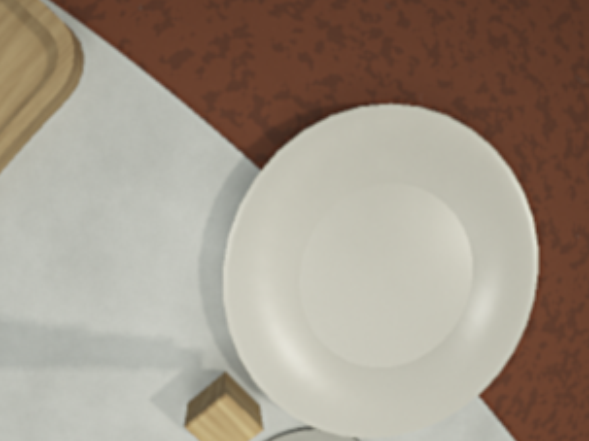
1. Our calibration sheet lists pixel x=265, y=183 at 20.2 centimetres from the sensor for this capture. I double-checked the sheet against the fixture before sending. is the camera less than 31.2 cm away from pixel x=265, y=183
yes
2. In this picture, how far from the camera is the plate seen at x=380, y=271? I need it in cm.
22.5 cm from the camera.
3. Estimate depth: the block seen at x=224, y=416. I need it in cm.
The camera is 19.6 cm from the block seen at x=224, y=416.
